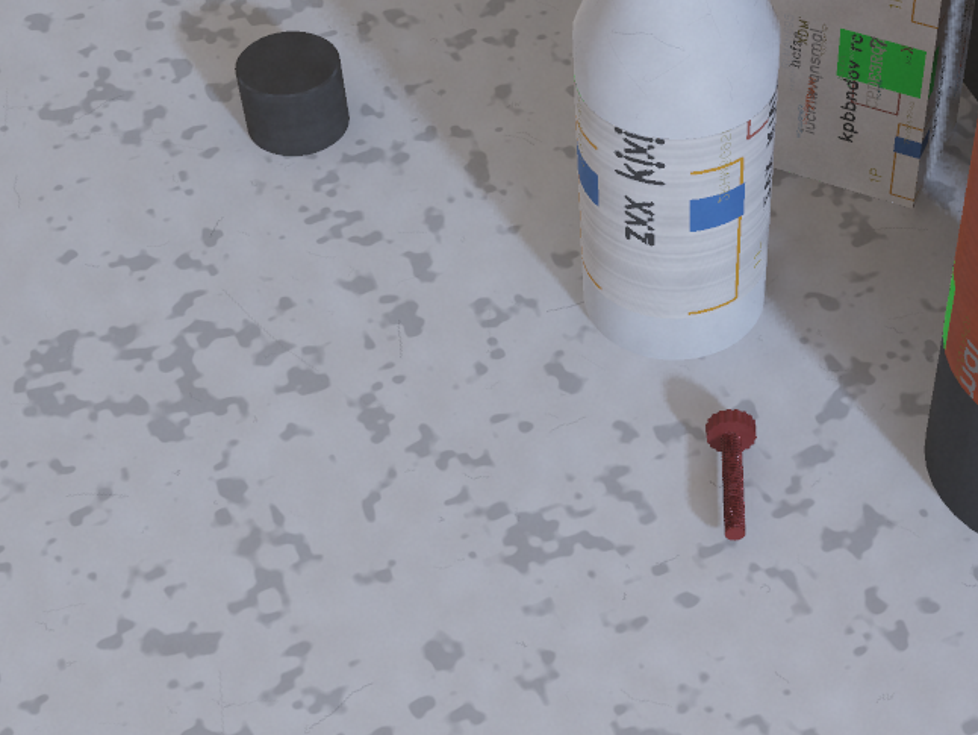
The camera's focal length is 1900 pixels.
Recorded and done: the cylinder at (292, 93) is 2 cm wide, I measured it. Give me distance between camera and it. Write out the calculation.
Real span = 2.0 cm (from the question)
Edges: (243, 103), (342, 83)
Apparent span = sqrt((342 - 243)^2 + (103 - 83)^2) = 101 px
Depth = focal length * real span / apparent span = 1900 * 2.0 / 101 = 37.6 cm
